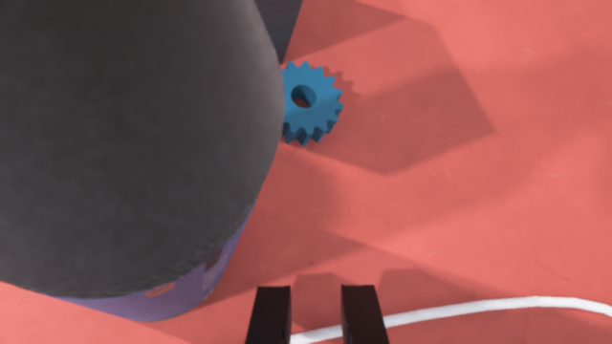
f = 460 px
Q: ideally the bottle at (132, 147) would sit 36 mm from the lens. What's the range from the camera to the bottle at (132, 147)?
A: approx. 40 mm
